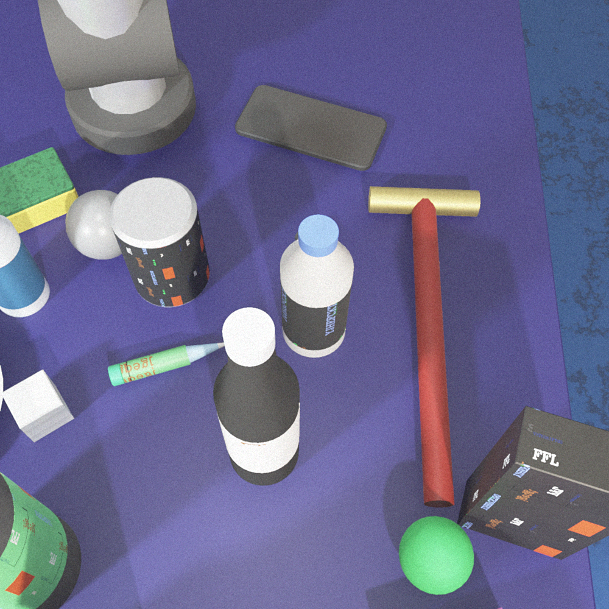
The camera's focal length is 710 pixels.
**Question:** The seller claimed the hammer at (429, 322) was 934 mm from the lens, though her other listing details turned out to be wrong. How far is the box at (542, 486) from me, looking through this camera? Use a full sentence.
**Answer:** The camera is separated from the box at (542, 486) by 447 mm.

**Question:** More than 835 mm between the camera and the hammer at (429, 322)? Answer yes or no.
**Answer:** No

